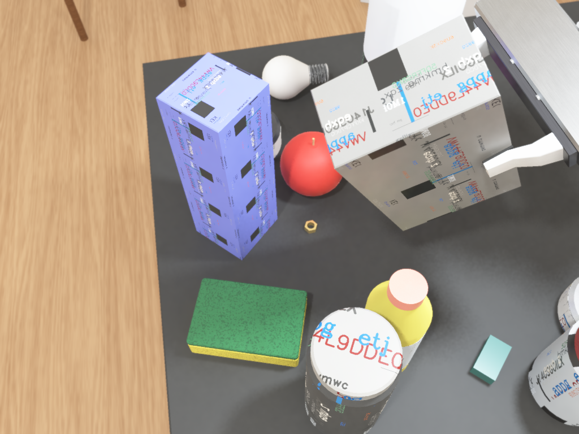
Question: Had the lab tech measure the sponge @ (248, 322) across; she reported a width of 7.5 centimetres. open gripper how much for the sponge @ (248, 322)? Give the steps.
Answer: Physical size ≈ 7.5 cm (given)
Answer: 7.5 cm
